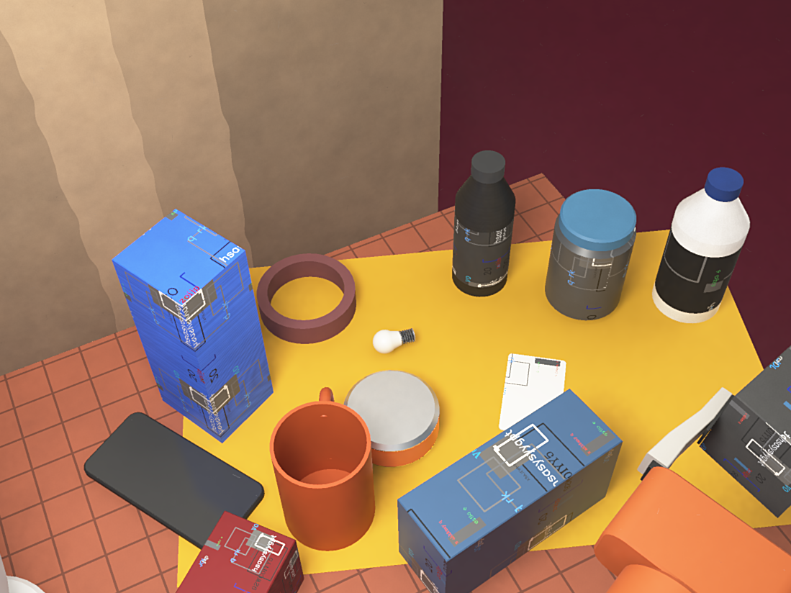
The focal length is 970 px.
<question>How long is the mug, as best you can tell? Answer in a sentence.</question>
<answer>Along its longest axis, the mug measures 5 inches.</answer>
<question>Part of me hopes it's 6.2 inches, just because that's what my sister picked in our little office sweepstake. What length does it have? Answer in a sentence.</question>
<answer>Along its longest axis, the mug measures 5 inches.</answer>
